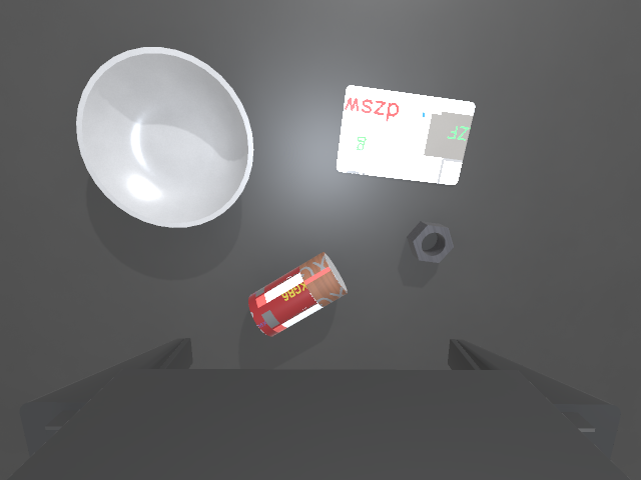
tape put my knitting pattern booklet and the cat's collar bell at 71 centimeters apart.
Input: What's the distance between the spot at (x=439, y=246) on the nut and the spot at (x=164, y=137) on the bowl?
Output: About 20 centimeters
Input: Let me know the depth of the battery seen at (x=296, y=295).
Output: About 19 centimeters
